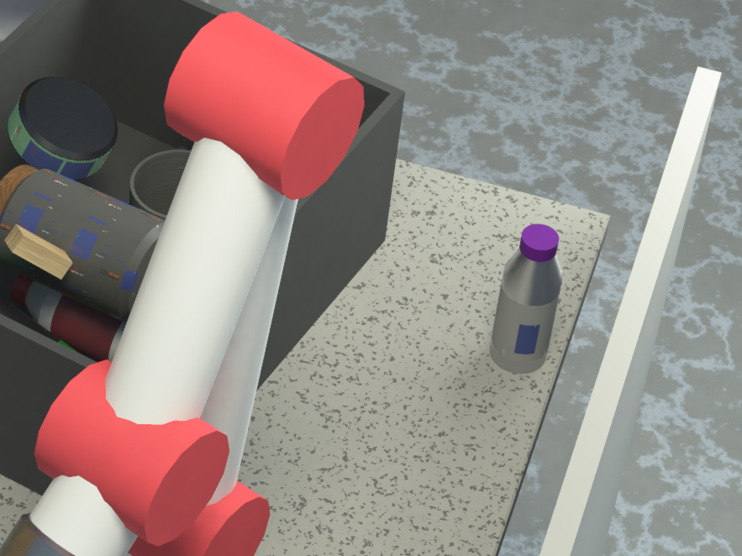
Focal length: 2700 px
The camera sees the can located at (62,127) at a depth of 2.16 metres.
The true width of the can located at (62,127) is 0.08 metres.
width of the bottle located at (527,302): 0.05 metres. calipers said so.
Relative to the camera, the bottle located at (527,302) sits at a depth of 2.29 metres.
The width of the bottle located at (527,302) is 0.05 metres.
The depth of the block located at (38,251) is 2.19 metres.
